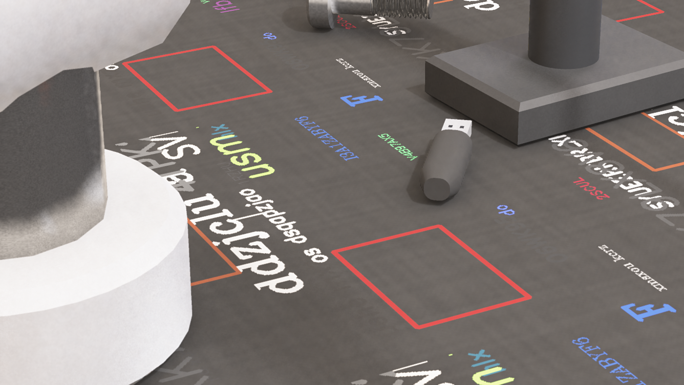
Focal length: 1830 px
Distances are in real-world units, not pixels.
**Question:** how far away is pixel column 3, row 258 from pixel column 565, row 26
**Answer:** Close to 8.8 inches.

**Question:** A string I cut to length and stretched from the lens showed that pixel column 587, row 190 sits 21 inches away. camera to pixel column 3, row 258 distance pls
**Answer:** The camera is 16.7 inches from pixel column 3, row 258.

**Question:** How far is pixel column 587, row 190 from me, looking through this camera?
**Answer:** I'll go with the given 21 inches.

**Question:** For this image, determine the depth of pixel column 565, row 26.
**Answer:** 22.5 inches from the camera.

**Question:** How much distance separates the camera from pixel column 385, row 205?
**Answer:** The camera is 20.7 inches from pixel column 385, row 205.

